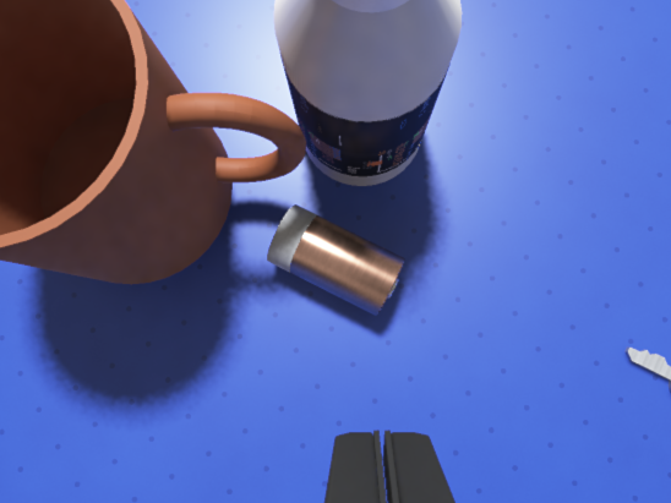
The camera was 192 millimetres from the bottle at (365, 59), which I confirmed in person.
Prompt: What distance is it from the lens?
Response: 192 millimetres

